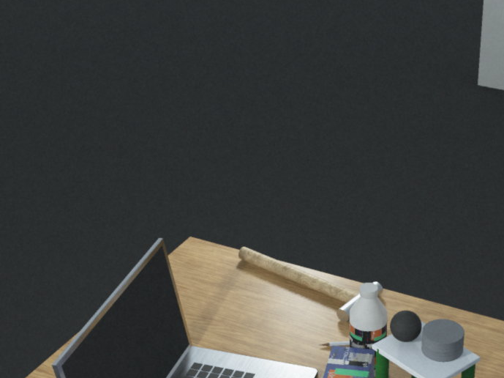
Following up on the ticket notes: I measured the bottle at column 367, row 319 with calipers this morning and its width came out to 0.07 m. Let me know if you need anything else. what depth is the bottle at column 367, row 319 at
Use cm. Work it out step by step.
Real span ≈ 7.0 cm (as stated)
Edge pixels: (350, 316), (386, 316)
Span in pixels = 386 − 350 = 36 px
Focal length ≈ 1110 px
Depth = focal length × real span ÷ span in pixels = 1110 × 7.0 ÷ 36 = 215.8 cm
